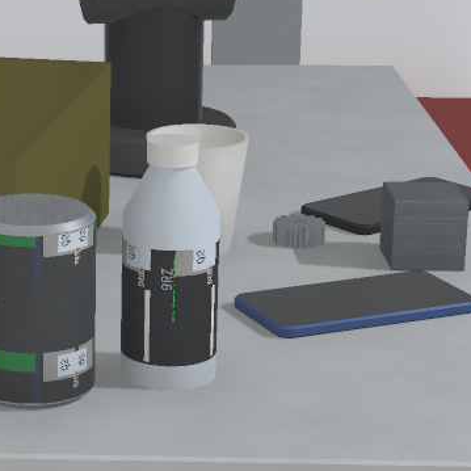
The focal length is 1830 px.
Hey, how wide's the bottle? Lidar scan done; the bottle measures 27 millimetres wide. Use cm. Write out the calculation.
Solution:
Real size ≈ 2.7 cm, as given
No estimate is needed, so the answer is 2.7 cm.
